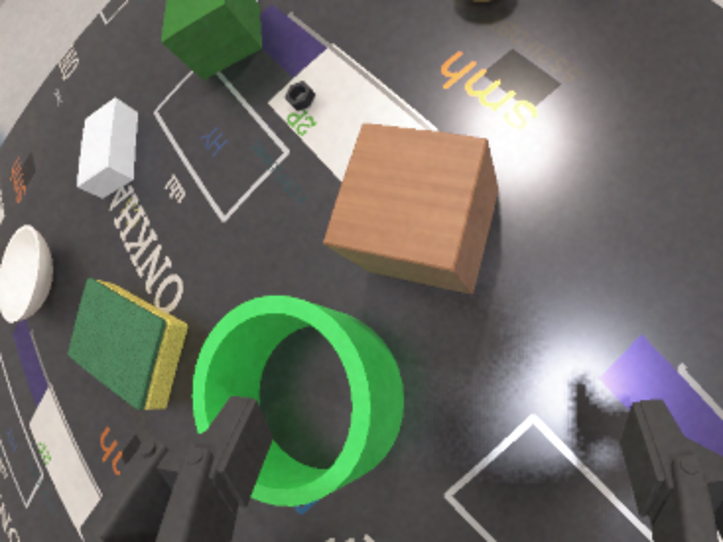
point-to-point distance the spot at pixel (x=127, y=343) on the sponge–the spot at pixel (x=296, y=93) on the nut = 18.4 cm
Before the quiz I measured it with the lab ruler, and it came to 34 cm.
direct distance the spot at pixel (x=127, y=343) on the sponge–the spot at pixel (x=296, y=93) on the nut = 34 cm
